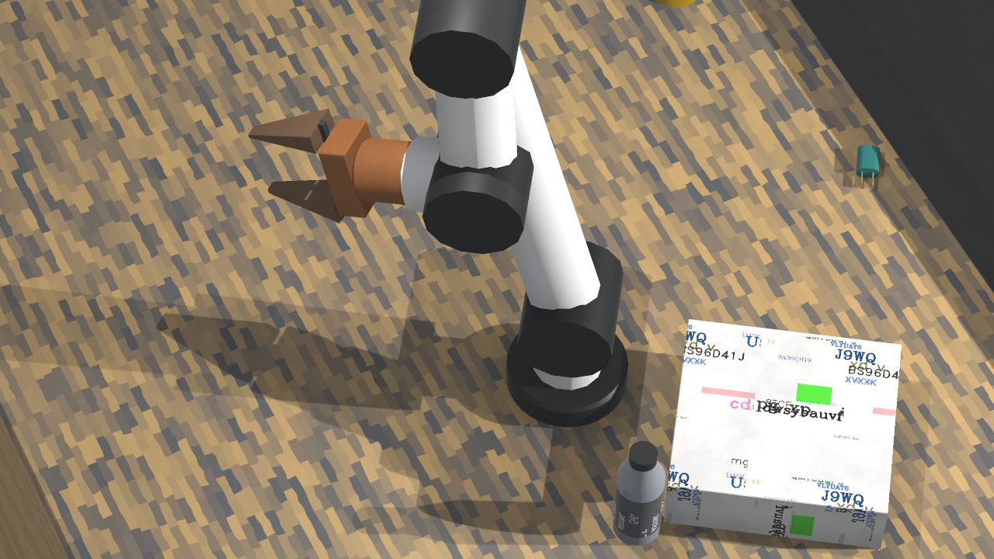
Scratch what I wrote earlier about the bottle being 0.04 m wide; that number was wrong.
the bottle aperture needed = 0.05 m
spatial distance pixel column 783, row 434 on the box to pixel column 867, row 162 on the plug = 0.43 m
